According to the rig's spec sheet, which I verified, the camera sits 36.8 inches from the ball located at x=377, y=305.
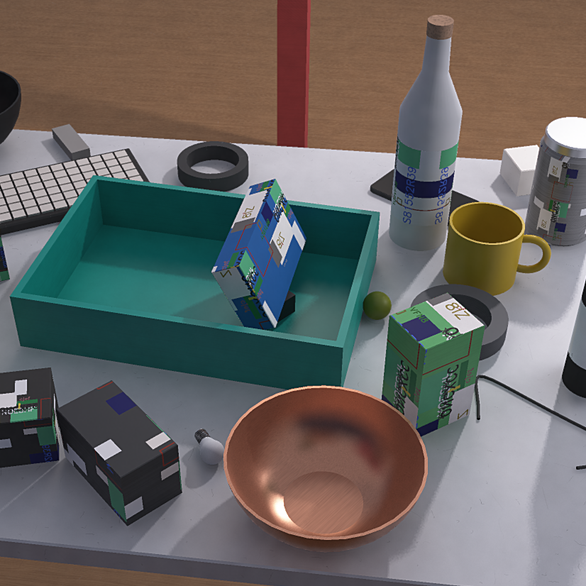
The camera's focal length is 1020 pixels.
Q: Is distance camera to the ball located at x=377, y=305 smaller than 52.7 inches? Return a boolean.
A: True
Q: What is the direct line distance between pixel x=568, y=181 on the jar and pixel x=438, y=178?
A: 5 inches
